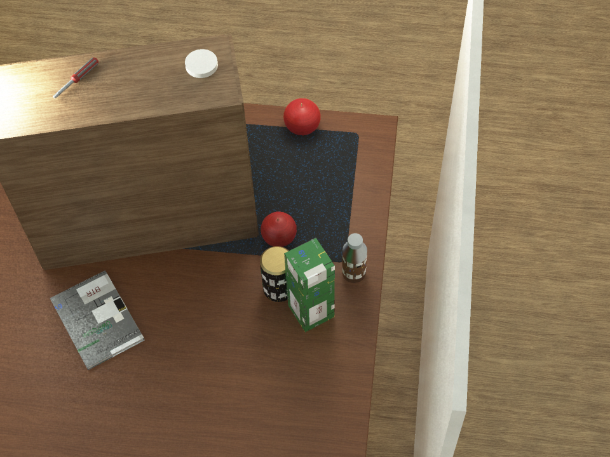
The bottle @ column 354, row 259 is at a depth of 2.05 m.
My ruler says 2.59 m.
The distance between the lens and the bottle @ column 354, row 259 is 2.59 m.
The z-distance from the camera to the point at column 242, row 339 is 2.61 m.
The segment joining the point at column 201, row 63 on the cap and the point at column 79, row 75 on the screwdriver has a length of 0.27 m.
